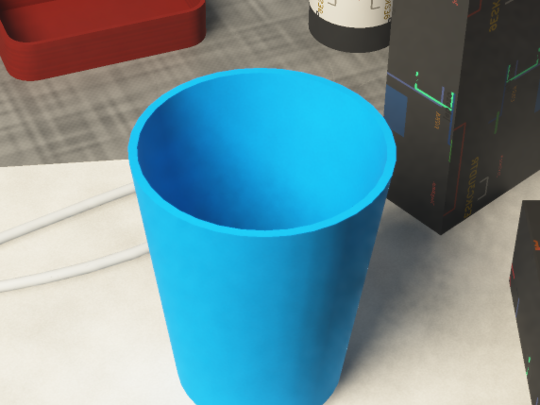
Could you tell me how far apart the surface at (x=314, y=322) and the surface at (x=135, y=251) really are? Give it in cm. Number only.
12.5
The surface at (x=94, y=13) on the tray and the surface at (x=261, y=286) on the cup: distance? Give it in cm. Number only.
29.7
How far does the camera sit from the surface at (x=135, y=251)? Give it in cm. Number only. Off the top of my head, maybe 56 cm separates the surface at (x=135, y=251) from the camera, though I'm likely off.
58.5
